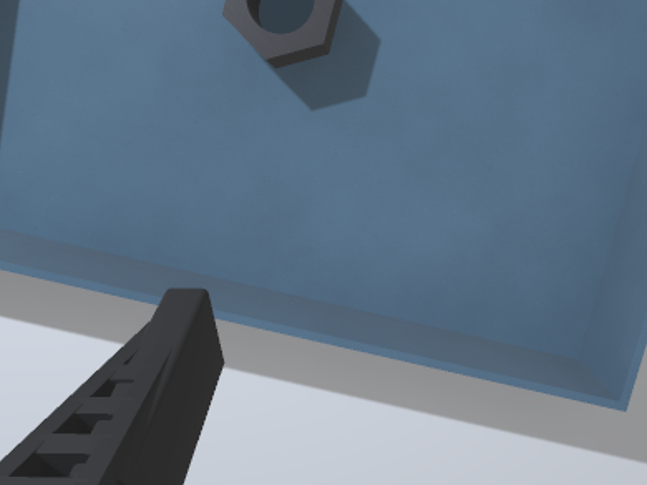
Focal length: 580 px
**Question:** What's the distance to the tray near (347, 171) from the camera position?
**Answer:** 9.4 inches.

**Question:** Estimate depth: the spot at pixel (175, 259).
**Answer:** 9.9 inches.

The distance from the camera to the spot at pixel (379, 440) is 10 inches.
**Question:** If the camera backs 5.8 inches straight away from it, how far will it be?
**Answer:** 15.8 inches.

